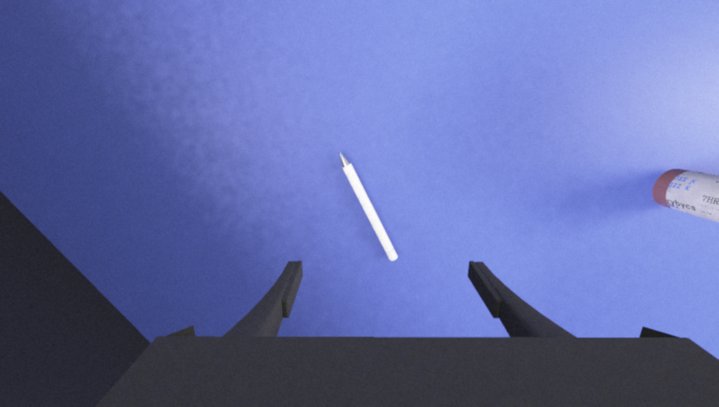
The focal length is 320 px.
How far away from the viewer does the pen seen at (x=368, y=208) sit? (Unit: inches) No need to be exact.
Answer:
13 inches
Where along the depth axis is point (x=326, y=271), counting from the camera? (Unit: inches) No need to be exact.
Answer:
14 inches
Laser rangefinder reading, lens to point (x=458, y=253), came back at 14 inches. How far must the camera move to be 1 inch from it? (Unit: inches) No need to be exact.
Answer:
13 inches
